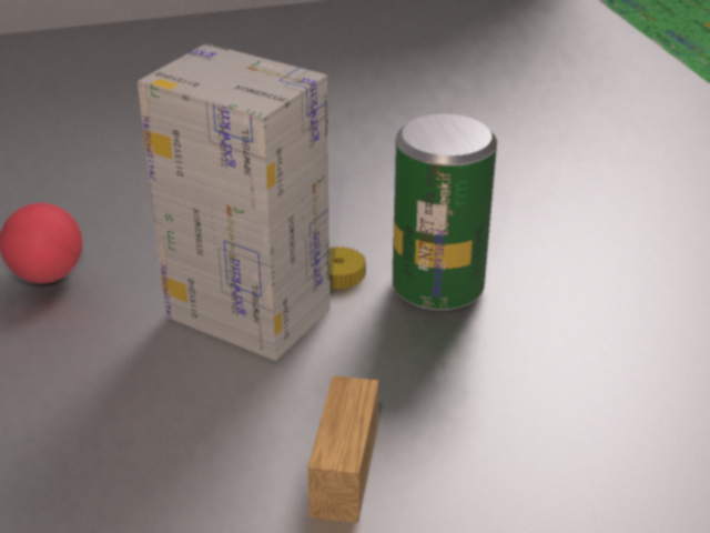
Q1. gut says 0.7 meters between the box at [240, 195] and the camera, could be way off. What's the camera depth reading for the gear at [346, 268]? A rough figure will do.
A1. Approx. 0.77 meters.

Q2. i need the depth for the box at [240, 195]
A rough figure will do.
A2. Approx. 0.64 meters.

